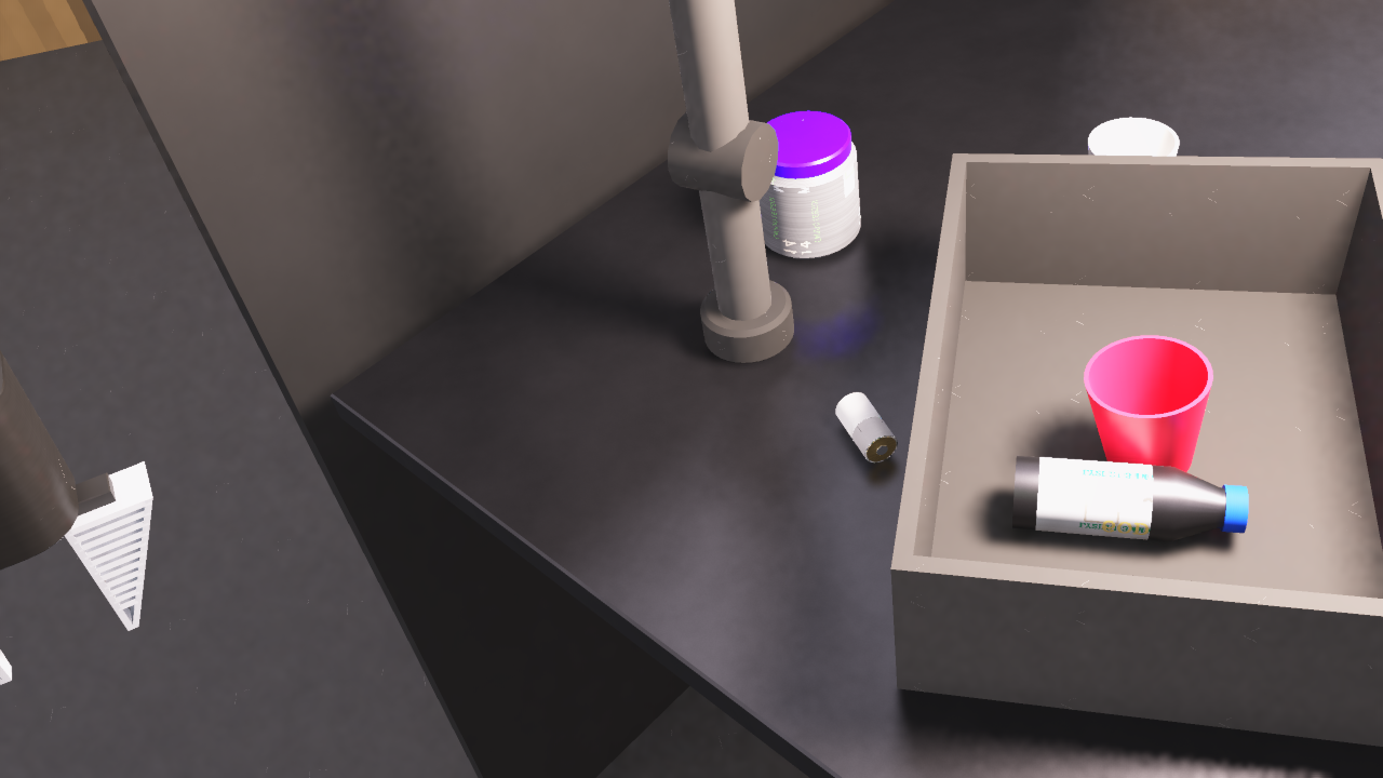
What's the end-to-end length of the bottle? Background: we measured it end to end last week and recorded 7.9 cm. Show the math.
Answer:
True size ≈ 7.9 cm (from the question)
There's nothing to calculate: the length is 7.9 cm.
